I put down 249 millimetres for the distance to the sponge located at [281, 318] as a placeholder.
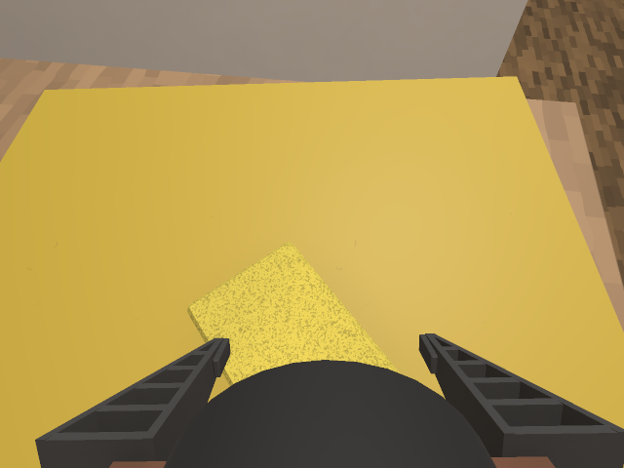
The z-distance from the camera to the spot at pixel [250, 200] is 269 millimetres.
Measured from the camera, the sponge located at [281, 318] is 181 millimetres away.
